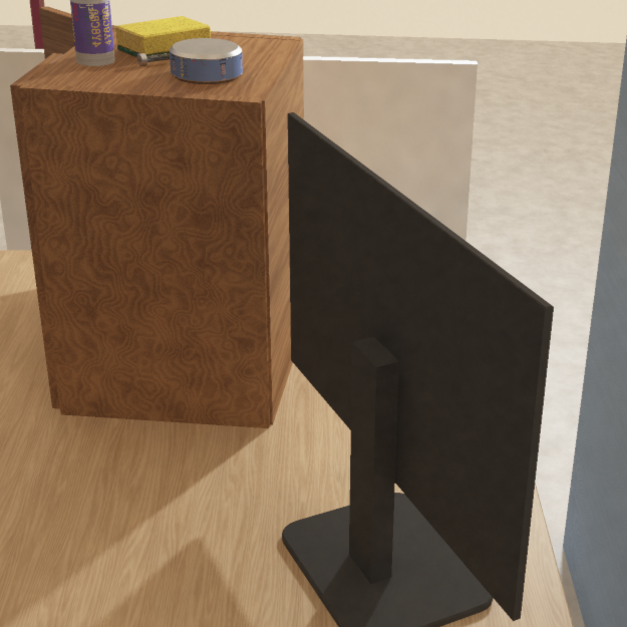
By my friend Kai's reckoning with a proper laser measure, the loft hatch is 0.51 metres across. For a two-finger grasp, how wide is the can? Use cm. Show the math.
Depth: about 134.3 cm
Opposite edges: (170, 61), (242, 61)
Size in the image = 242 - 170 = 72 px
Focal length: about 1140 px
Physical size = depth * size in the image / focal length = 134.3 * 72 / 1140 = 8.5 cm
